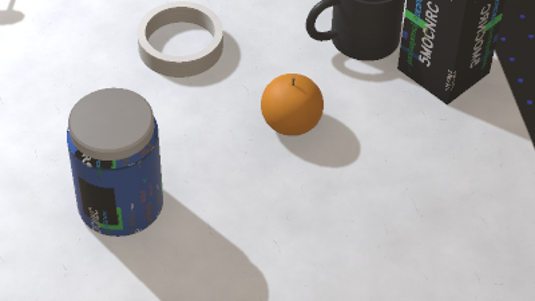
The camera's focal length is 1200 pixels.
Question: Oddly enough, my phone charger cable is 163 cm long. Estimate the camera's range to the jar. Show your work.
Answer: Physical size ≈ 8.0 cm
Endpoints: (71, 165), (159, 159)
Apparent size = √((159 - 71)² + (165 - 159)²) = 88 px
Depth = focal length · physical size / apparent size = 1200 · 8.0 / 88 = 109.1 cm
